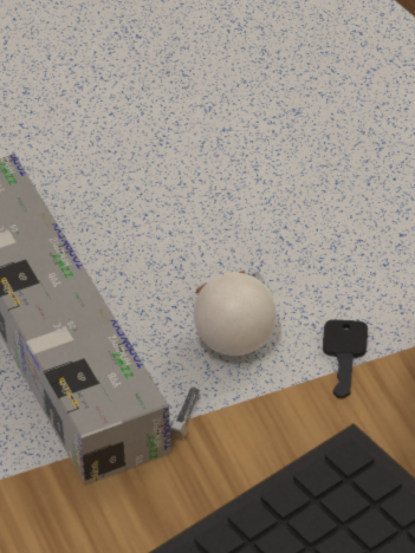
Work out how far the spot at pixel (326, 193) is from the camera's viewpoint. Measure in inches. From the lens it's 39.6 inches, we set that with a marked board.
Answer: Using the given value, 39.6 inches.
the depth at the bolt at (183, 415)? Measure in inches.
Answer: 36.1 inches from the camera.
